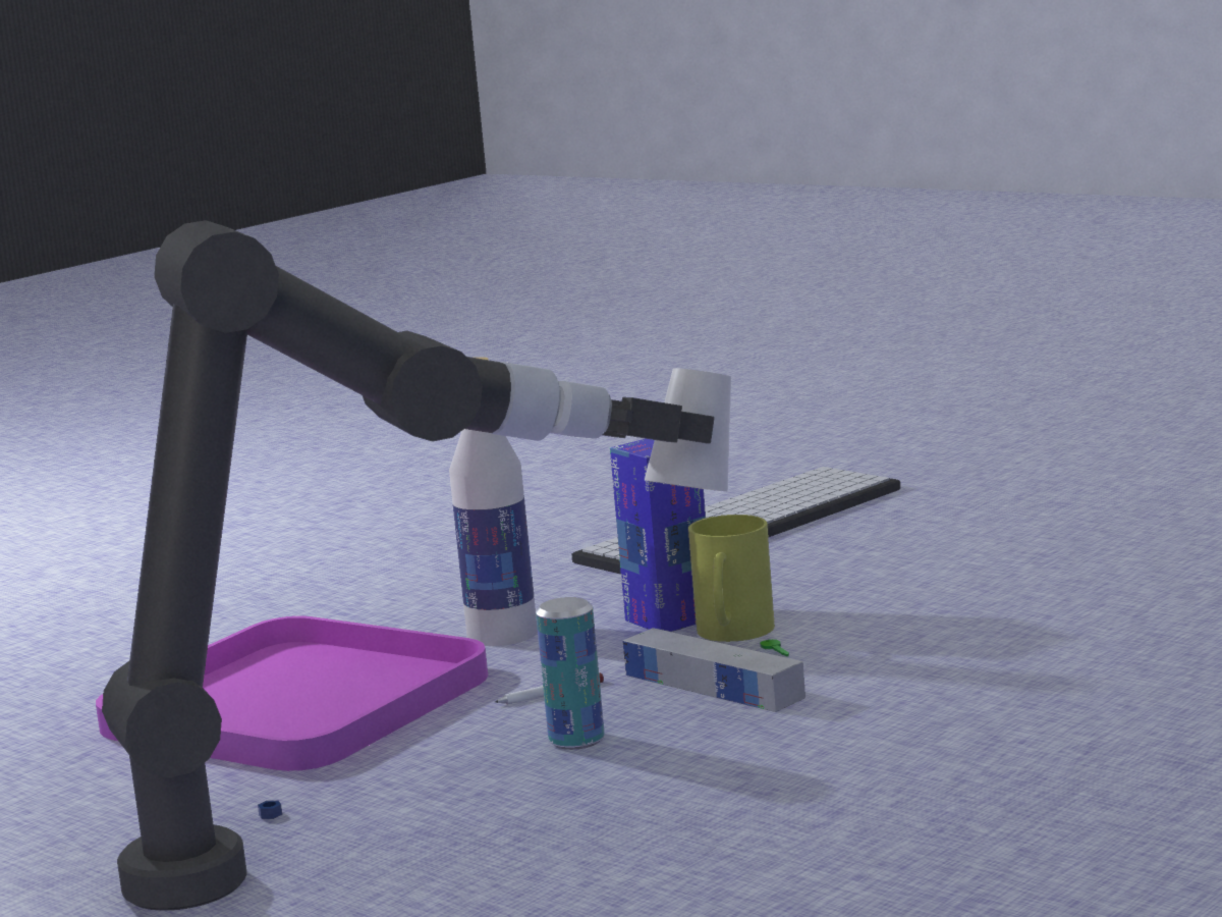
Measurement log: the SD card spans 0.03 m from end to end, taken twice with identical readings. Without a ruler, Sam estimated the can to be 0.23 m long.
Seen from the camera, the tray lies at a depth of 2.49 m.
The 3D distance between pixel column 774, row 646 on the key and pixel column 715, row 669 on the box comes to 0.15 m.
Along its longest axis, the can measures 0.14 m.
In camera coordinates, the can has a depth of 2.24 m.
